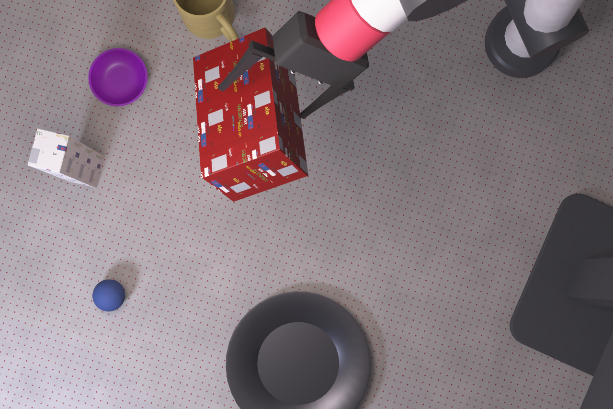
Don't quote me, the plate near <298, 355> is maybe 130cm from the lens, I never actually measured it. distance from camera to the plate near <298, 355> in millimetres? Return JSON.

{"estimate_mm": 1177}

